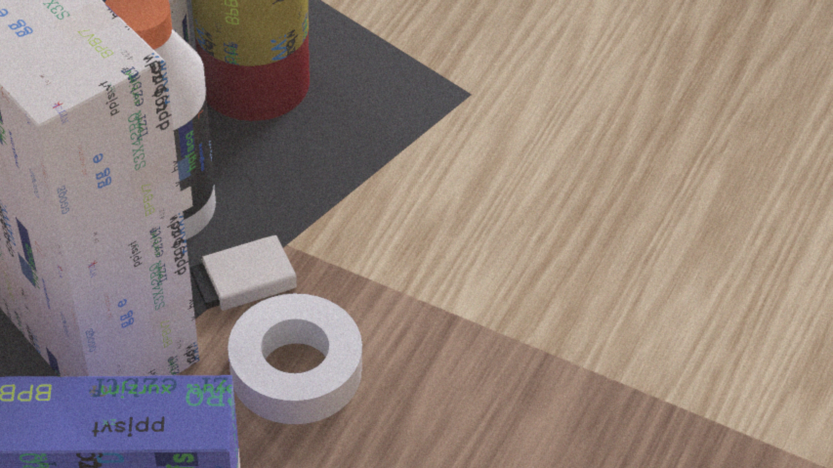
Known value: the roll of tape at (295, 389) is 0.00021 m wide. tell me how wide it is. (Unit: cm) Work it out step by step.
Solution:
0.00021 m can't be right, so I'll go by the picture.
Distance ≈ 78.4 cm
Endpoints: (229, 359), (361, 359)
Size in pixels = 361 − 229 = 132 px
Focal length ≈ 1690 px
Physical size = distance × size in pixels ÷ focal length = 78.4 × 132 ÷ 1690 = 6.1 cm
